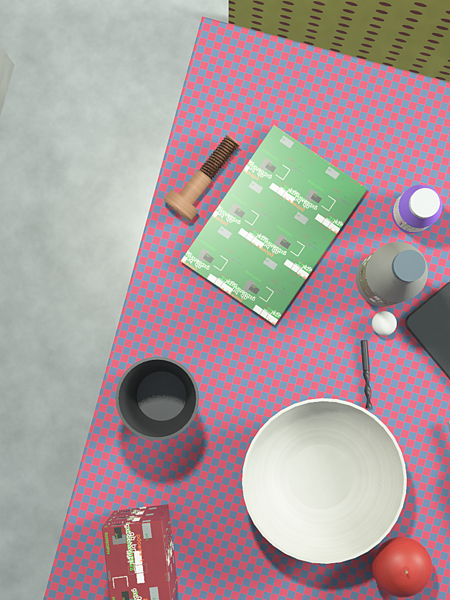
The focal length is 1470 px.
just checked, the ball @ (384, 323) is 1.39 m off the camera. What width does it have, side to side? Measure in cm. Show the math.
Depth = 139.0 cm (your figure)
Opposite edges: (372, 323), (396, 323)
Size in the image = 396 - 372 = 24 px
Actual size = depth × size in the image / focal length = 139.0 × 24 / 1470 = 2.3 cm
